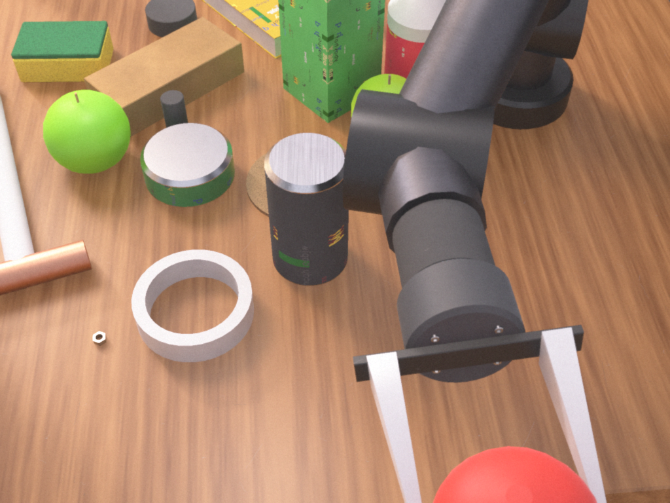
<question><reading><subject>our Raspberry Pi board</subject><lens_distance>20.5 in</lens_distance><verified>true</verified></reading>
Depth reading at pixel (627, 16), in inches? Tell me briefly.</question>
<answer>Depth: 38.3 in.</answer>
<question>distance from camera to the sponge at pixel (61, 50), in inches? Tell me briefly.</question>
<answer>34.3 in, roughly.</answer>
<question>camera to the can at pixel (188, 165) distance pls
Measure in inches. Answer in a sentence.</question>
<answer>The depth is 30.1 in.</answer>
